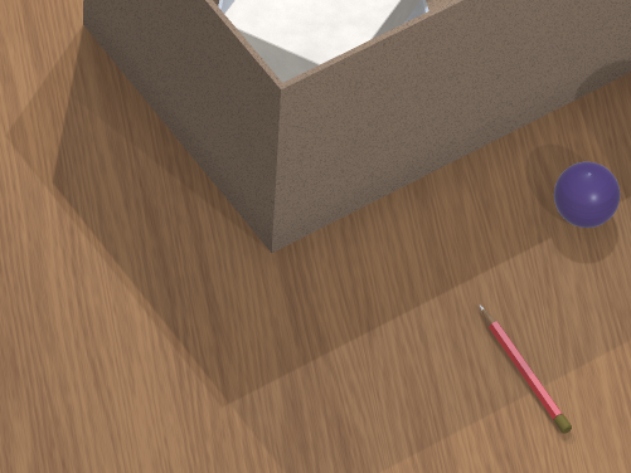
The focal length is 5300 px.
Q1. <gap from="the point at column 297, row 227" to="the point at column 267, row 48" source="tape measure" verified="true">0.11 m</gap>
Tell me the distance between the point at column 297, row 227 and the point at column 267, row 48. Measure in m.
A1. 0.11 m

